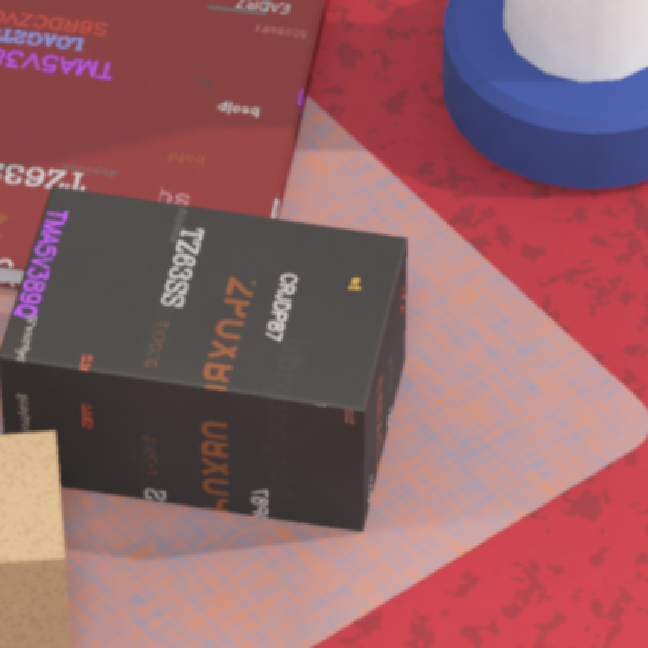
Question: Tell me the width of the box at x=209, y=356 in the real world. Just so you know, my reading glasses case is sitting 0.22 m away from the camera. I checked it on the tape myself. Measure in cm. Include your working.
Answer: Distance ≈ 152.0 cm
Opposite edges: (6, 328), (397, 386)
Apparent size = √((397 - 6)² + (386 - 328)²) = 395 px
Focal length ≈ 4730 px
Actual size = distance · apparent size / focal length = 152.0 · 395 / 4730 = 12.7 cm
